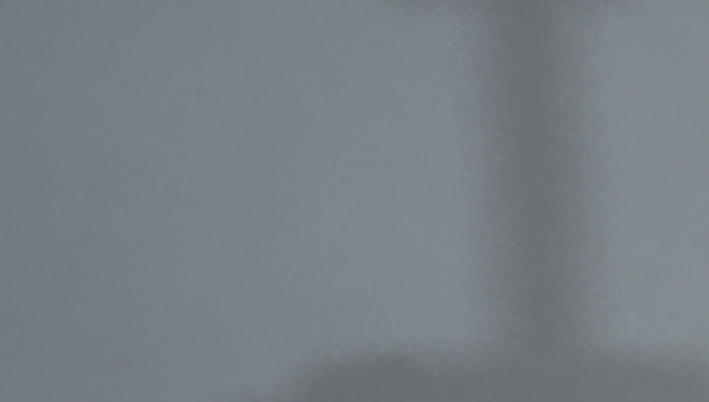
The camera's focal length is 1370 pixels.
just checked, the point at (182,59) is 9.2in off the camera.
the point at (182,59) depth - 9.2in
